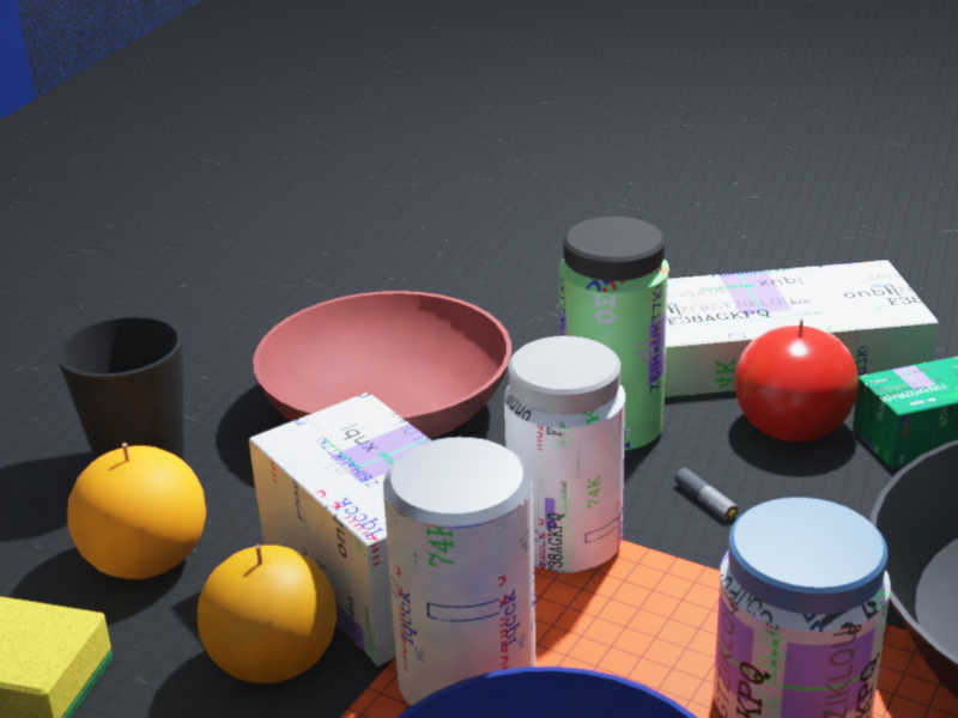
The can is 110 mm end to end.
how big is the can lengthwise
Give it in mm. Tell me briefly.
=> The overall length of the can works out to 110 mm.
